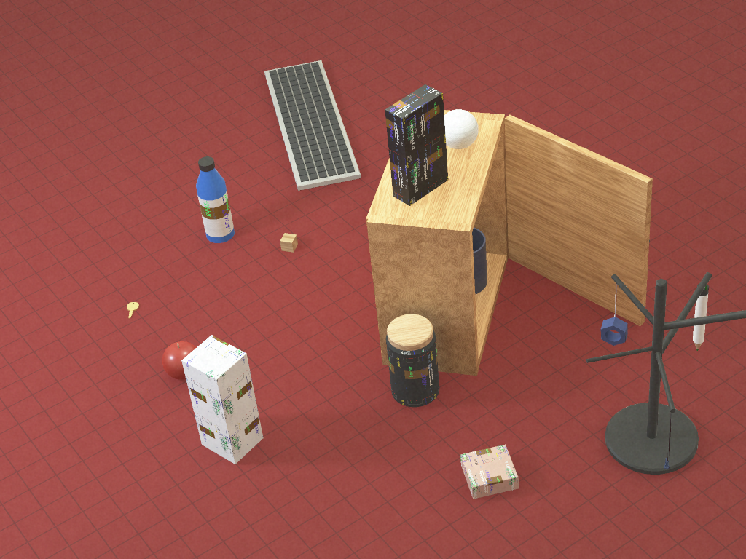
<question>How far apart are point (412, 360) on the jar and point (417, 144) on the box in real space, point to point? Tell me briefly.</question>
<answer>approx 0.4 m</answer>
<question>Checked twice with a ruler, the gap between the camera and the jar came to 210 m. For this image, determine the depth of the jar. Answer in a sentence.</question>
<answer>About 2.4 m, going by the photo. Is 210 m a typo?</answer>
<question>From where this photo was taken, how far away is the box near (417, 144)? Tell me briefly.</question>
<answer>Around 2.3 m.</answer>
